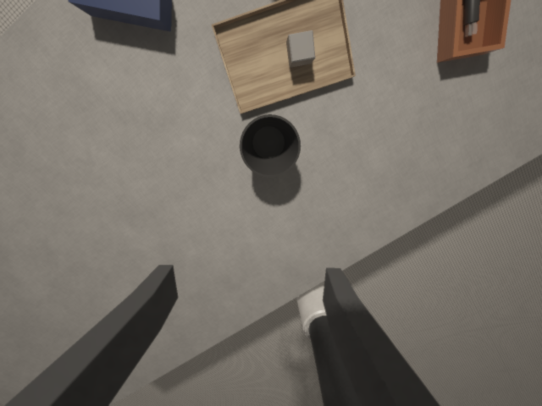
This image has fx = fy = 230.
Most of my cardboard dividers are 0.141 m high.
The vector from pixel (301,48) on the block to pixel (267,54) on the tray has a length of 0.056 m.
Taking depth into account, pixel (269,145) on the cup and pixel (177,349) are 0.495 m apart.
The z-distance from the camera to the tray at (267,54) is 0.346 m.
